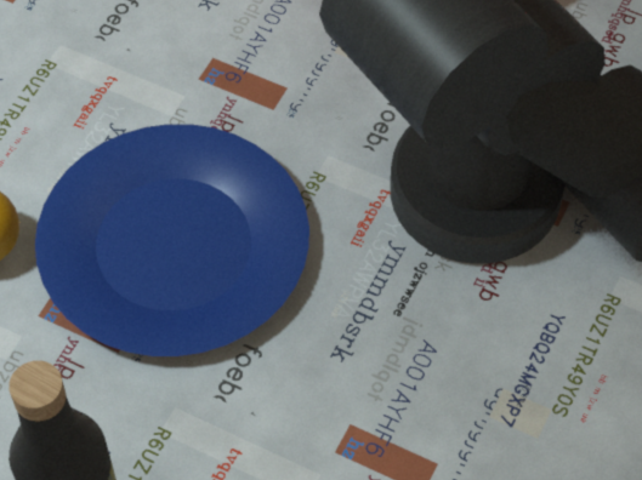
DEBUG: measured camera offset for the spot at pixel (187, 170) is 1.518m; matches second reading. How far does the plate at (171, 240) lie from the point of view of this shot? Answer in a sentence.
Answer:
Relative to the camera, the plate at (171, 240) sits at a depth of 1.482m.
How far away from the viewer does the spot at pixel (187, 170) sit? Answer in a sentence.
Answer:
Seen from the camera, the spot at pixel (187, 170) lies at a depth of 1.518m.
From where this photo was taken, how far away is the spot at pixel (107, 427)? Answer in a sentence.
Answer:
Measured from the camera, the spot at pixel (107, 427) is 1.39m away.
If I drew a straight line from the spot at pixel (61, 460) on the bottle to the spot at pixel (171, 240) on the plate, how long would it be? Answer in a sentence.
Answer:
Going straight from the spot at pixel (61, 460) on the bottle to the spot at pixel (171, 240) on the plate covers 0.36m.
